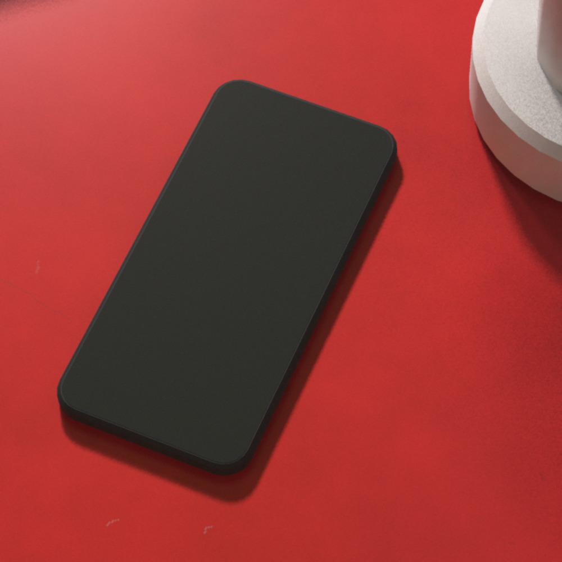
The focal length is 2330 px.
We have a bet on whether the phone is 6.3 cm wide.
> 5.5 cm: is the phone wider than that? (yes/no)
Yes
